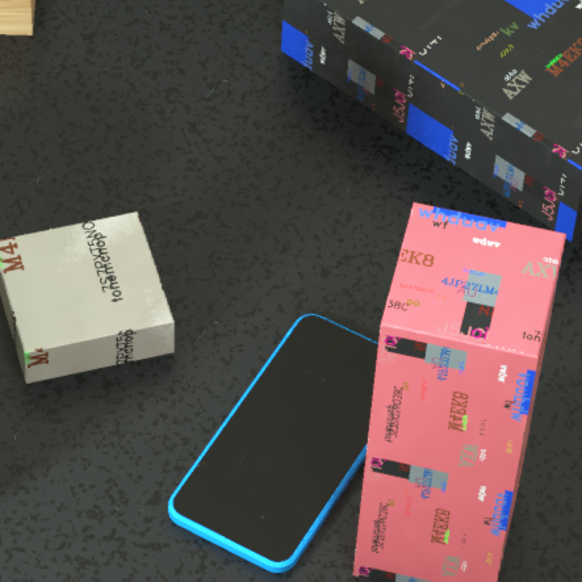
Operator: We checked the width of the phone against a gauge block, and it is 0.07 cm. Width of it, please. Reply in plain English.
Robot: 0.07 cm can't be right. It looks like about 0.07 m.
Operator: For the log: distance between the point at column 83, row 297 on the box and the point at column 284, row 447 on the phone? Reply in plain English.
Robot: Roughly 0.13 m.
